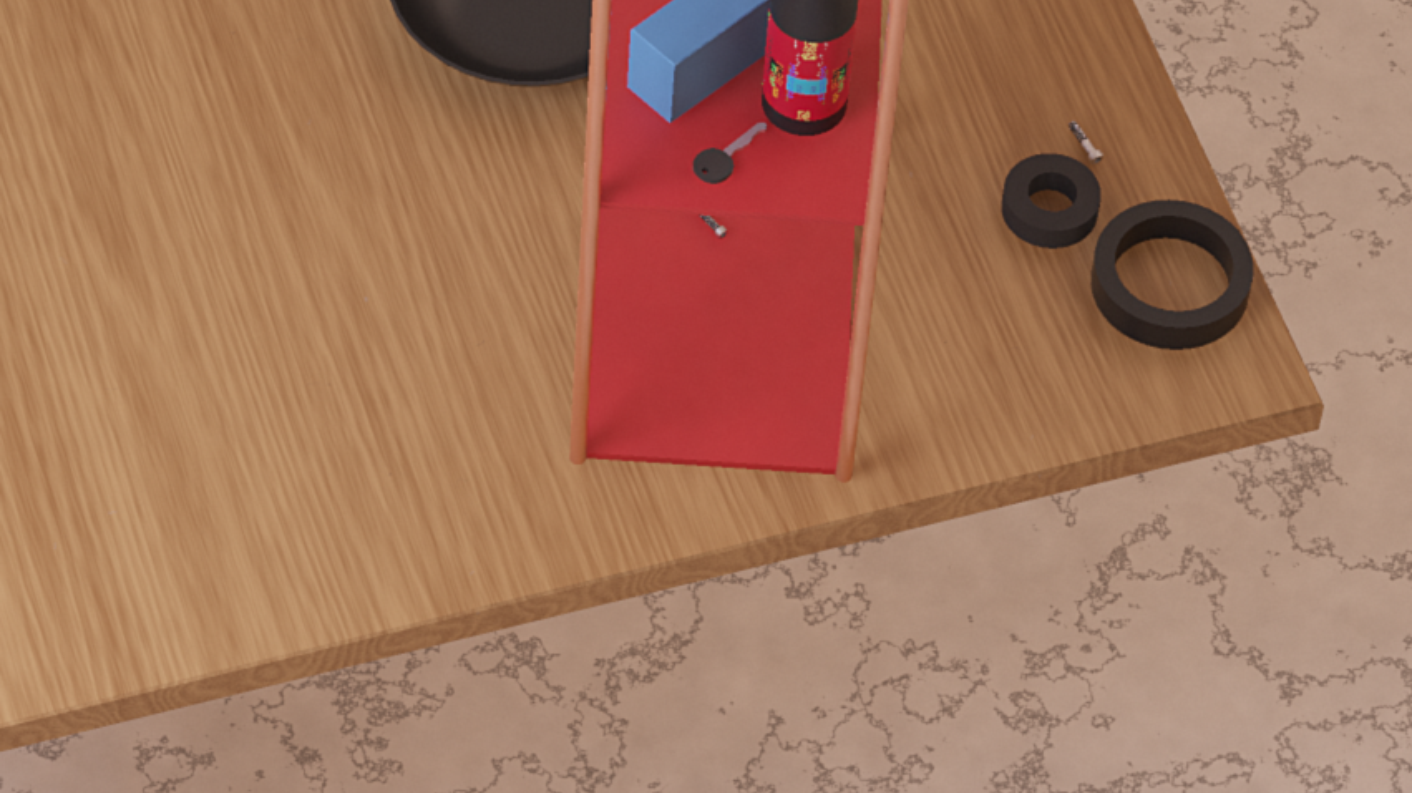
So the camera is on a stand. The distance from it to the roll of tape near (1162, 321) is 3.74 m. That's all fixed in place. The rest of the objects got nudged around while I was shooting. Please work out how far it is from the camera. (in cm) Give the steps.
Distance from the camera = 374.0 cm (as stated)
So the depth is 374.0 cm.
